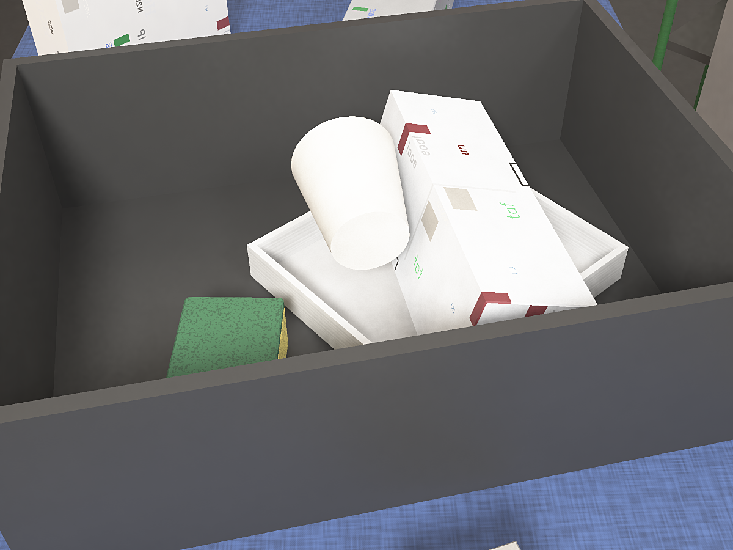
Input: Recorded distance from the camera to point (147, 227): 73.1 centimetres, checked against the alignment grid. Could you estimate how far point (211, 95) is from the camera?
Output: 70.9 centimetres from the camera.
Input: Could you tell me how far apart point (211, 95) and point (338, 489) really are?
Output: 34.8 centimetres
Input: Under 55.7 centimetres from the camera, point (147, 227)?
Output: No
